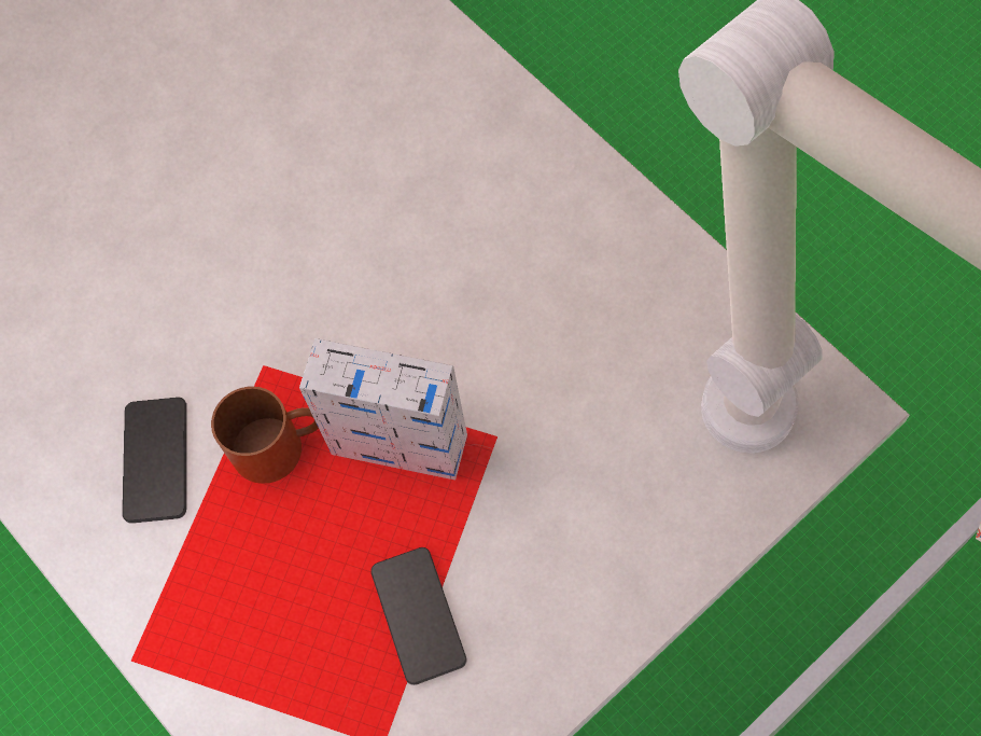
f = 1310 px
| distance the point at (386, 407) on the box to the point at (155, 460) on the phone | 1.2 feet |
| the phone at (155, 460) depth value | 5.3 feet |
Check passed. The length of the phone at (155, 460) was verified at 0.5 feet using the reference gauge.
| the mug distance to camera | 5.2 feet |
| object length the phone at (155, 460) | 0.5 feet |
